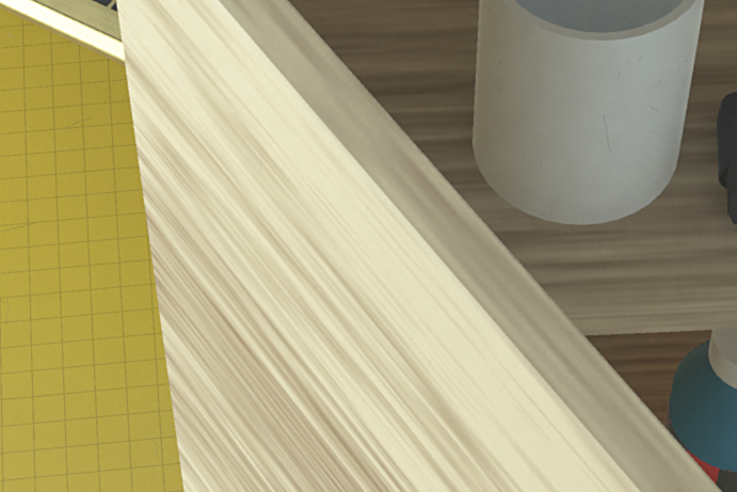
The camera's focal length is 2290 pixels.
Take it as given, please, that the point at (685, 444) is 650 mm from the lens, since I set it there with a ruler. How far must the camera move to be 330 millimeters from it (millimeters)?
320 millimeters
